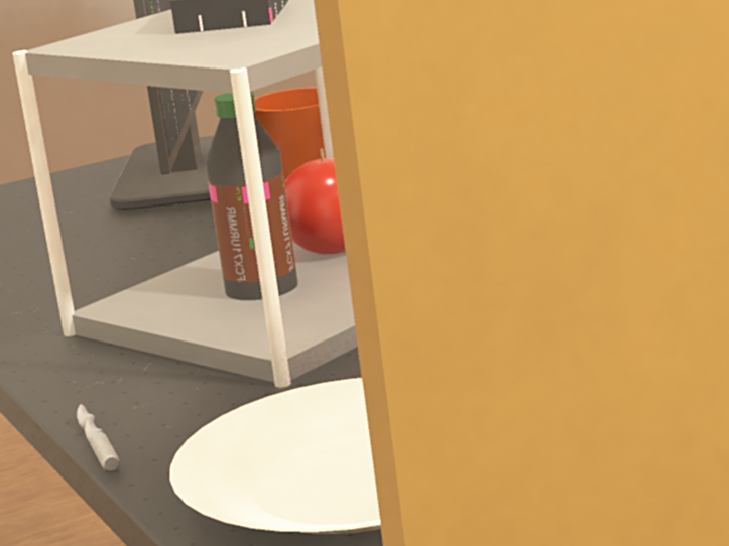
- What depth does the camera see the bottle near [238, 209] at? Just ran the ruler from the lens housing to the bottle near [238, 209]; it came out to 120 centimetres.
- 120 centimetres.
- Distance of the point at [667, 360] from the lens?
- 64.3 centimetres.
